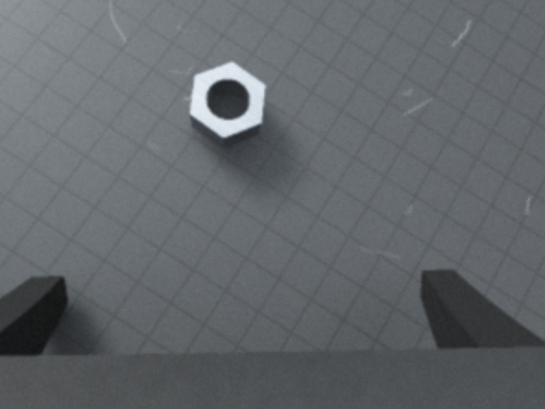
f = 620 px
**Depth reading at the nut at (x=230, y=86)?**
14.7 cm

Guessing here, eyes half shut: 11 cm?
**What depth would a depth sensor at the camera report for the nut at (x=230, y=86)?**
14.7 cm

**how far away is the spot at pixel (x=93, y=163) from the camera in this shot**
14.3 cm

